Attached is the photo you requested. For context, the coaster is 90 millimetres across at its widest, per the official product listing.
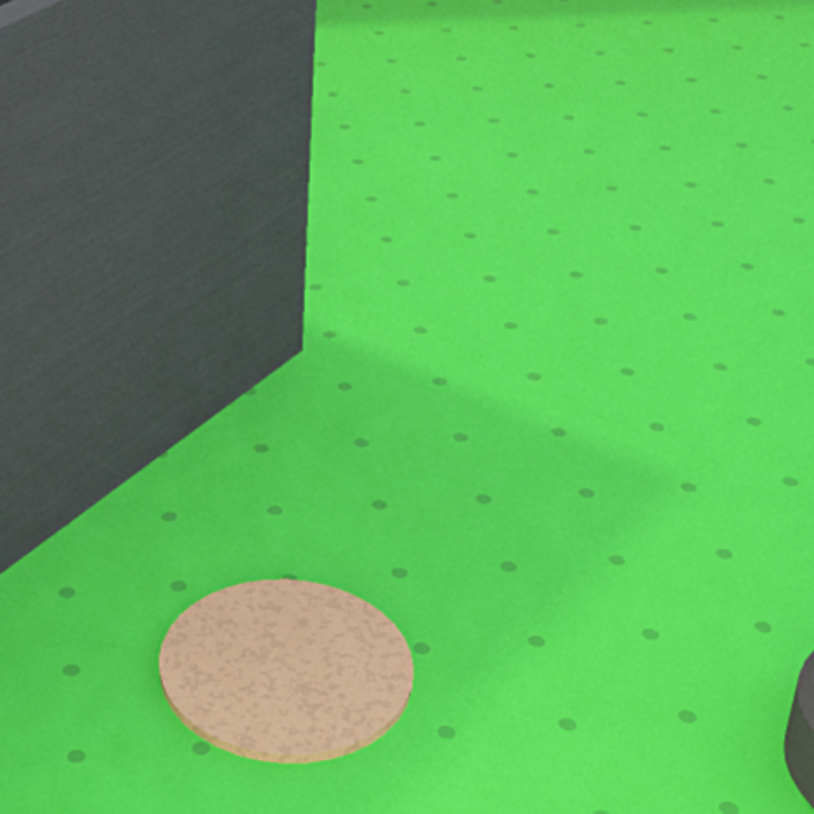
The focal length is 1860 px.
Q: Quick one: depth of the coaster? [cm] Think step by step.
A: Actual span ≈ 9.0 cm (from the question)
Edges: (160, 671), (413, 671)
Apparent span = 413 − 160 = 253 px
Depth = focal length × actual span / apparent span = 1860 × 9.0 / 253 = 66.2 cm
